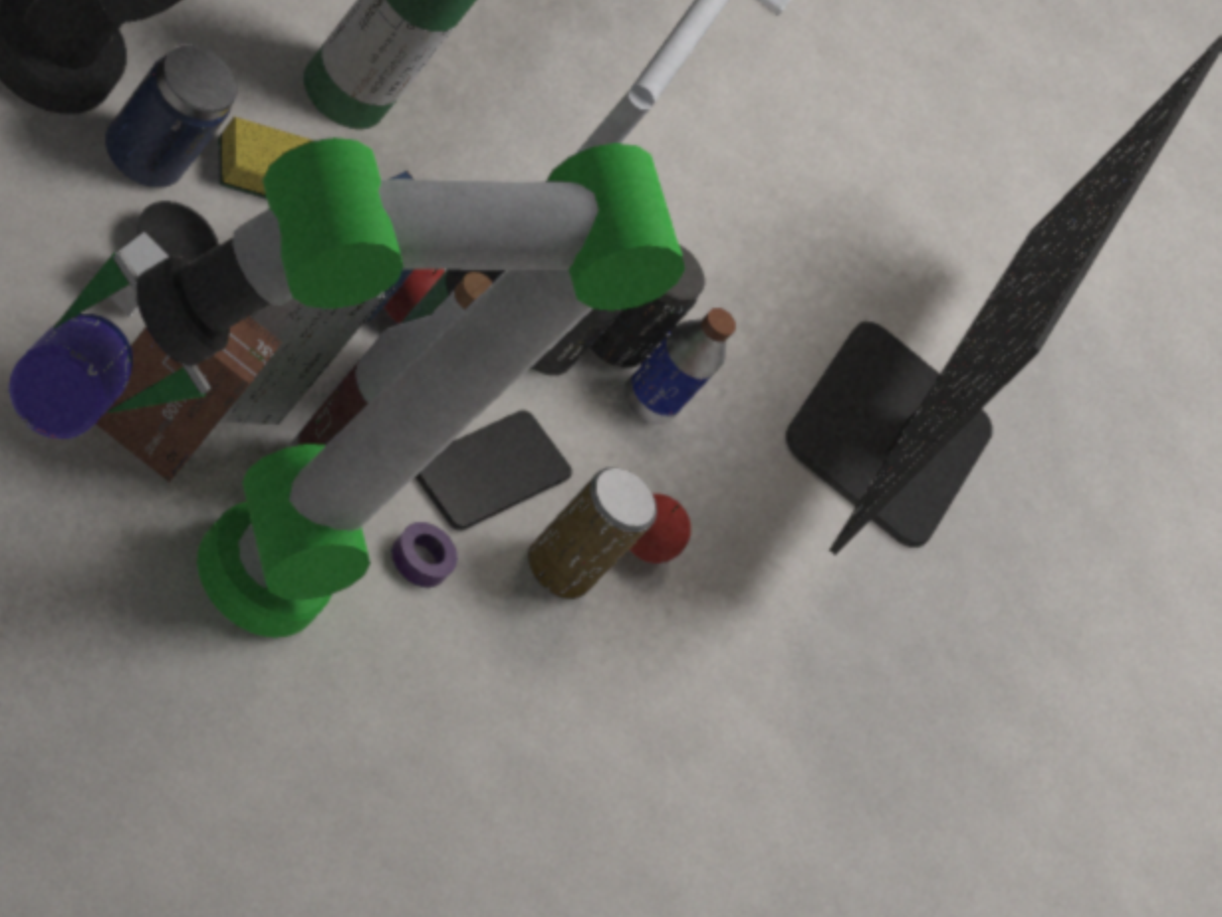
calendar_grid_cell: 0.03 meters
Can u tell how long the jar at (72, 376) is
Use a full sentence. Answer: The span of the jar at (72, 376) along its longest direction is 0.11 meters.
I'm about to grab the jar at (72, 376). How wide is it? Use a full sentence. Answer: The width of the jar at (72, 376) is 0.08 meters.
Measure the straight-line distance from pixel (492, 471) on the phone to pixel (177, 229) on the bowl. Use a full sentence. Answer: The 3D distance between pixel (492, 471) on the phone and pixel (177, 229) on the bowl comes to 0.36 meters.
